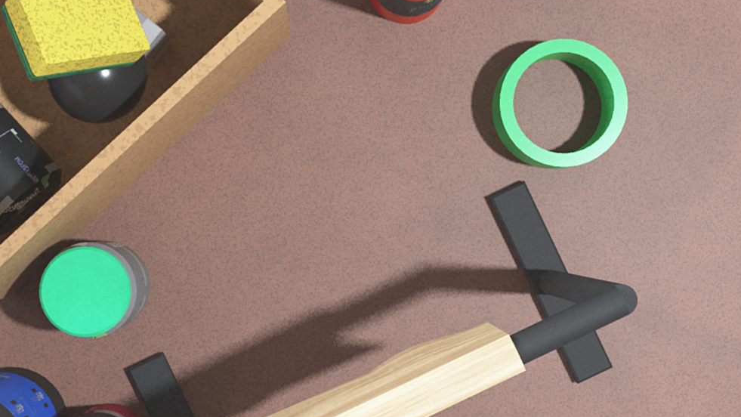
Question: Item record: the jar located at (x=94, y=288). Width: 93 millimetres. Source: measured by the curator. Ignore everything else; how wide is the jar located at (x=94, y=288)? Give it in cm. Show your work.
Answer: Physical size = 9.3 cm (from the question)
So the width is 9.3 cm.
